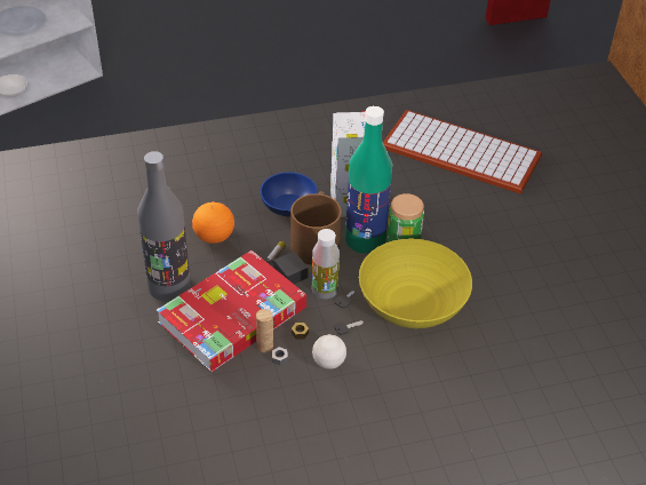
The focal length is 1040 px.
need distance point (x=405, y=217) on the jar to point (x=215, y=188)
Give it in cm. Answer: 41 centimeters
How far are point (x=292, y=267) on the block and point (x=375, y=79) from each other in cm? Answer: 186 centimeters
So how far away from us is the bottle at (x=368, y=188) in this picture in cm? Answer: 182 centimeters
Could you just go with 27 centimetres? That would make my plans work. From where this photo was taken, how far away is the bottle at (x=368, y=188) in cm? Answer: 182 centimeters
